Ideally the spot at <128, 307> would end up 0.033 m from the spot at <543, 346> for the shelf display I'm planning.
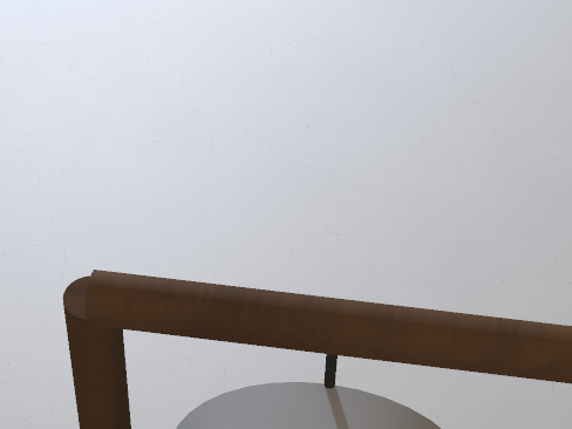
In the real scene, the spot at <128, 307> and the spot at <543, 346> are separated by 0.115 m, point to point.
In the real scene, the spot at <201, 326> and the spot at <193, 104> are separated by 0.757 m, point to point.
